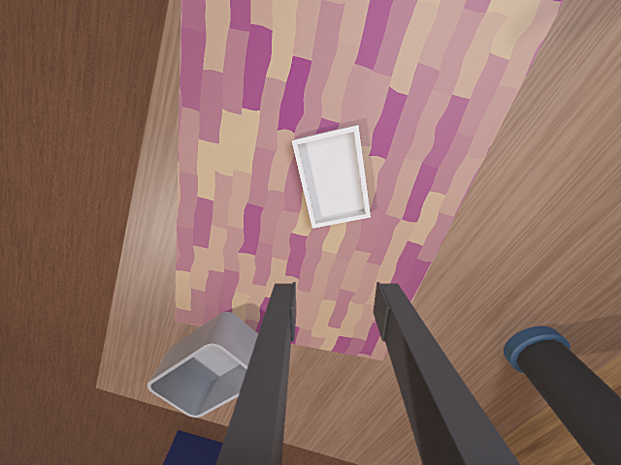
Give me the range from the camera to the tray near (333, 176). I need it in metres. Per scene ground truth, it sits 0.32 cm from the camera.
About 0.323 metres, going by the photo. Is 0.32 cm a typo?
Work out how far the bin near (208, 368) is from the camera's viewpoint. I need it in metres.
around 0.473 metres
